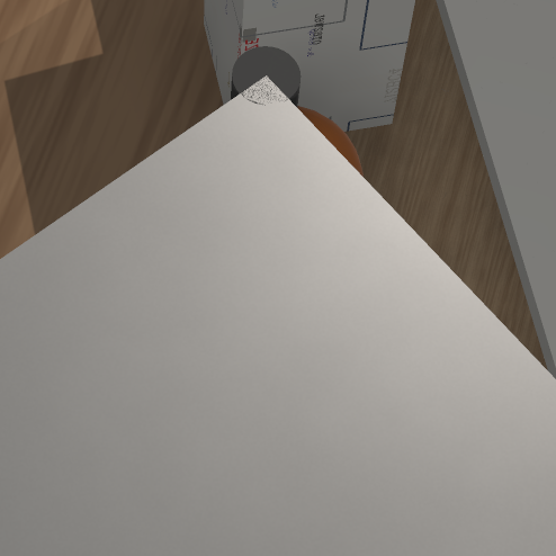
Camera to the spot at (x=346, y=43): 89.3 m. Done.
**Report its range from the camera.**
Roughly 89.3 centimetres. The 89.3 m figure must have the wrong number or unit.

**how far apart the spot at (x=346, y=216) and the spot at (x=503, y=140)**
44.8 centimetres

